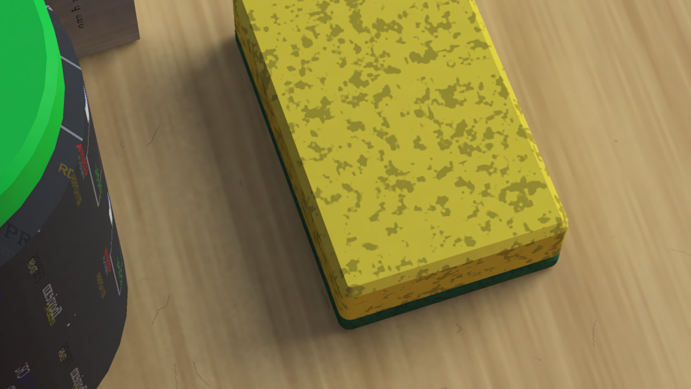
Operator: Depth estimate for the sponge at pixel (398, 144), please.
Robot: approx. 48.2 cm
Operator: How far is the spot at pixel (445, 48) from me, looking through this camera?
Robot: approx. 49.4 cm
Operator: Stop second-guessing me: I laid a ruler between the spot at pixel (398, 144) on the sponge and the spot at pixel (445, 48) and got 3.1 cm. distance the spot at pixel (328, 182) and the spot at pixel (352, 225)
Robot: approx. 1.3 cm
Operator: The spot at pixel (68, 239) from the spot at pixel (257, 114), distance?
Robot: approx. 12.5 cm
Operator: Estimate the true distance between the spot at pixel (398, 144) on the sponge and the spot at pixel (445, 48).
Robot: 3.1 cm
